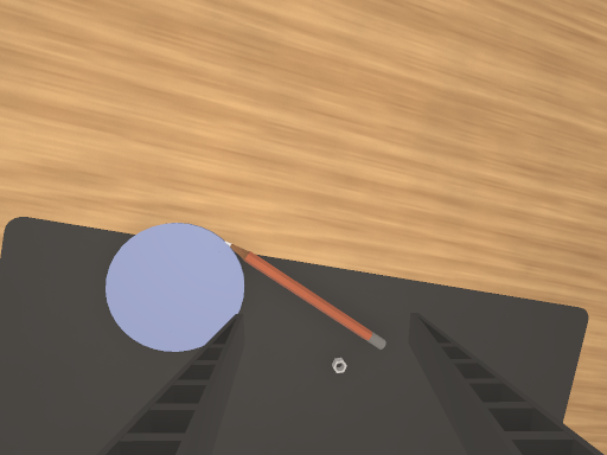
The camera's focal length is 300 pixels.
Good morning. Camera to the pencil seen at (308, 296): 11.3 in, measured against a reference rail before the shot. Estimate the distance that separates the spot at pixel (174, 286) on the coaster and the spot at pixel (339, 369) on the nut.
7.2 in
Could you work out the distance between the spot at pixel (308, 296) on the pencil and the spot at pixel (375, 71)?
9 in
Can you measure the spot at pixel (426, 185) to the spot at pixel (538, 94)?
6.4 in
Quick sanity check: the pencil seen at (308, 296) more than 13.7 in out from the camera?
no
